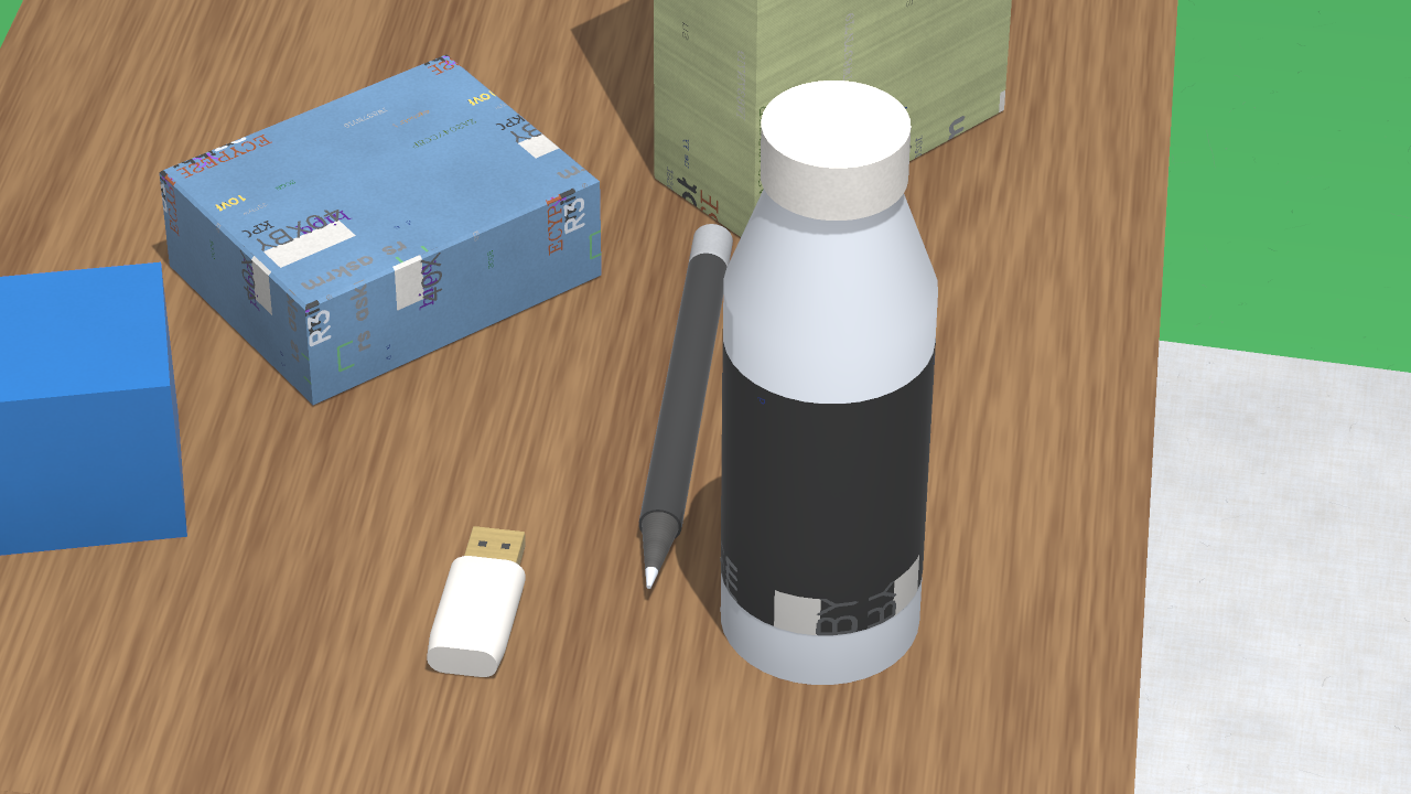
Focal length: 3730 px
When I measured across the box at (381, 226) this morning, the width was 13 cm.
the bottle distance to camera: 106.3 cm
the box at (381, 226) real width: 13 cm
